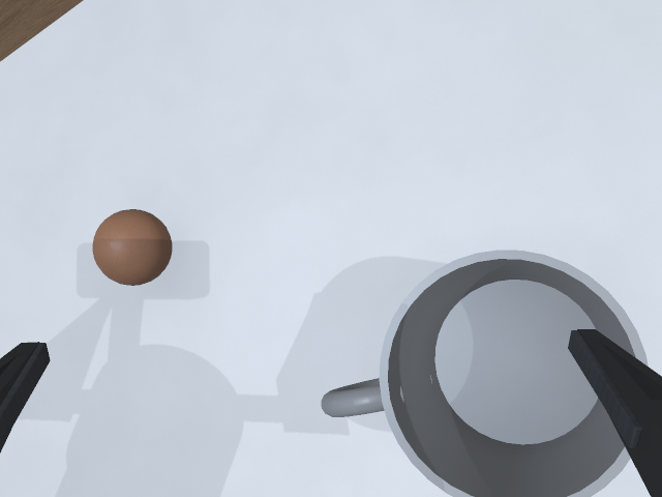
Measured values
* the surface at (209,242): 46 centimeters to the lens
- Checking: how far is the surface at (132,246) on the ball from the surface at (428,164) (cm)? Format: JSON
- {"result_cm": 20.1}
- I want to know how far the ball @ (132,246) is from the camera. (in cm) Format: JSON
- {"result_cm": 42.2}
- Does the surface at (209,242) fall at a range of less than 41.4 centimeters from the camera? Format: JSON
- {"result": false}
